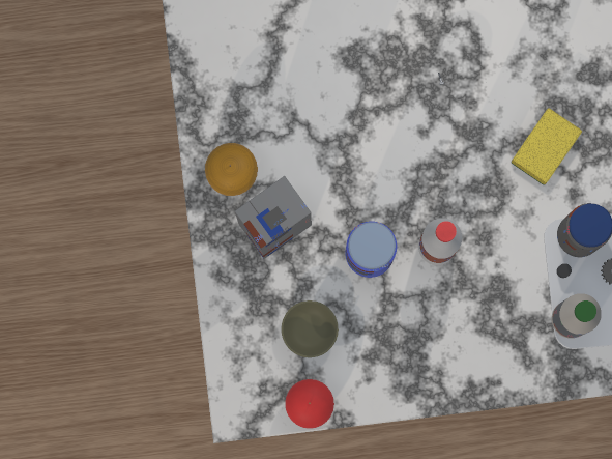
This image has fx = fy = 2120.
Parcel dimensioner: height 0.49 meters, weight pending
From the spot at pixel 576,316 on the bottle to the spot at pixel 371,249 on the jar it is 0.37 meters.
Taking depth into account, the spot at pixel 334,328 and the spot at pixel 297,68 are 0.42 meters apart.
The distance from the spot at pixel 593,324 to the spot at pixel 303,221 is 0.48 meters.
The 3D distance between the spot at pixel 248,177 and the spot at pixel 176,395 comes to 0.79 meters.
